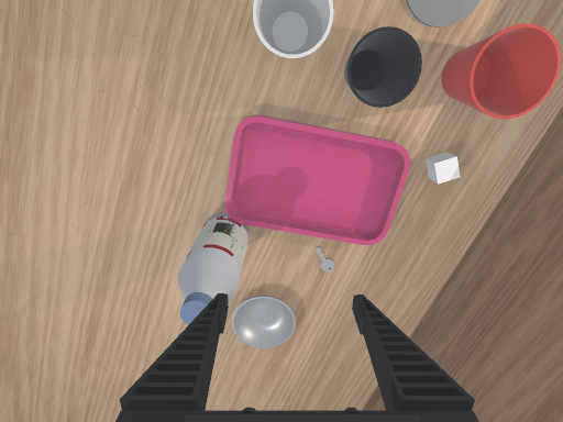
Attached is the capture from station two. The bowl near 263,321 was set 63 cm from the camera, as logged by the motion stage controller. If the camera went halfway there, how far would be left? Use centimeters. It works out to 31.5 centimeters.
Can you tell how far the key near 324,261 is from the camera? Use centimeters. The depth is 58.3 centimeters.
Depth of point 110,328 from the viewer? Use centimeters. It's 64.2 centimeters away.
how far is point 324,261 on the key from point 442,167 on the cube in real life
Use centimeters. Straight line: 23.9 centimeters.
